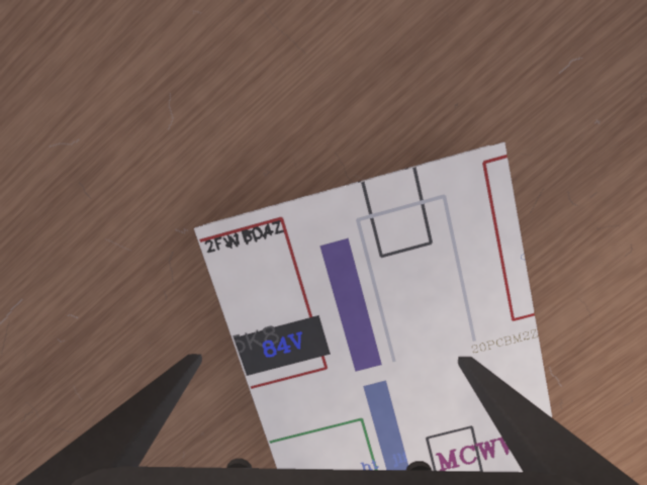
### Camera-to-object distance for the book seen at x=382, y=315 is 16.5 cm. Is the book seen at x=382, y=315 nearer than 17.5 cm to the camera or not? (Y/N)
Y.

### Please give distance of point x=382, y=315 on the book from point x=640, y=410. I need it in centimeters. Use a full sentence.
From point x=382, y=315 on the book to point x=640, y=410 it is 16.2 cm.

